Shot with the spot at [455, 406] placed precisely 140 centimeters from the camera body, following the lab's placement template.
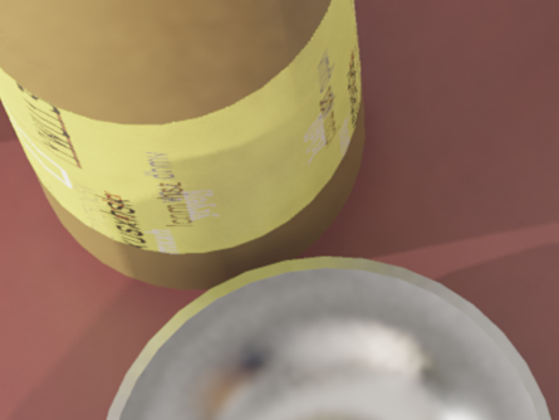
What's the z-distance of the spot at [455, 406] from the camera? 140 centimeters
